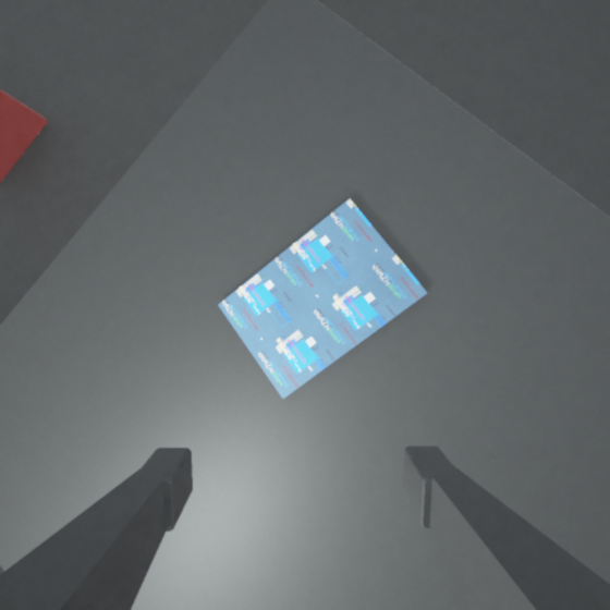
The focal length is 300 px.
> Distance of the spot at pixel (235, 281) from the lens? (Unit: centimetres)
38.7 cm.
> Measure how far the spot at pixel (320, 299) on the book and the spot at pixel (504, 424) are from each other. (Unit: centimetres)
23.9 cm.
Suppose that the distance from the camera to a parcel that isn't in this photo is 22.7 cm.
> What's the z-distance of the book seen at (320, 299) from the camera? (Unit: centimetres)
35.7 cm.
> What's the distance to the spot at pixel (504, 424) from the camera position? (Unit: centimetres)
32.3 cm.
